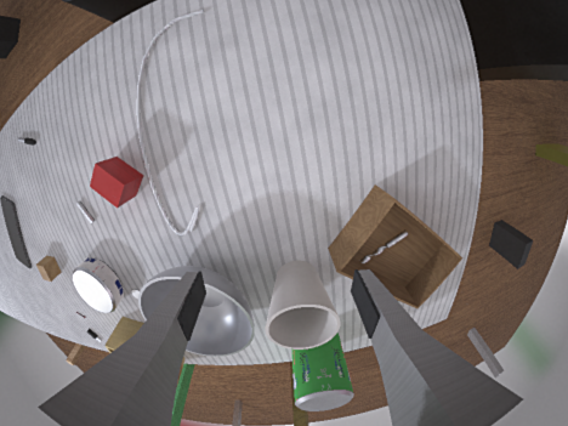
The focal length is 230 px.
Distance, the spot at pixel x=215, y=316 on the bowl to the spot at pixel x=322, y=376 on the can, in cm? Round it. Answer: 16 cm
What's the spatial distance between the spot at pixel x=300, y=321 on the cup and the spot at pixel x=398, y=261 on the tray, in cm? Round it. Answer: 14 cm
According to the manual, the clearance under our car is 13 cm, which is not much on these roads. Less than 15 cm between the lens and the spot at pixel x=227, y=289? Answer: No
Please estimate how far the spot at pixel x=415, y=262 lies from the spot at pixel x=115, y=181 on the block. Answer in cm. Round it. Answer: 35 cm
